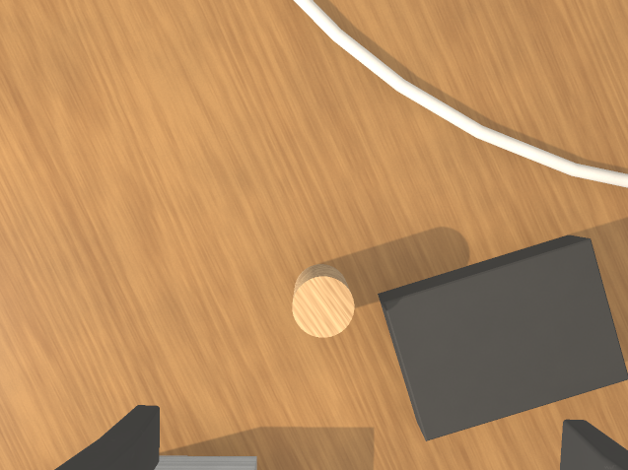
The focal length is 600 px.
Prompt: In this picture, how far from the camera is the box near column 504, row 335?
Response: About 291 mm.

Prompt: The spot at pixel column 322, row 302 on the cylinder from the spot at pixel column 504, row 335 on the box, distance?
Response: roughly 93 mm

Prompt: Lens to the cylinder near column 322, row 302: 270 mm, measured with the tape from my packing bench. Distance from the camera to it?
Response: The answer is 270 mm.

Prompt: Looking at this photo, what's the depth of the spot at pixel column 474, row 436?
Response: 321 mm.

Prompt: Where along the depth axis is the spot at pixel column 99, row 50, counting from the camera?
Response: Depth: 304 mm.

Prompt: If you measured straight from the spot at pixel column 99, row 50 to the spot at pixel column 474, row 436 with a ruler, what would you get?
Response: It comes to 282 mm.

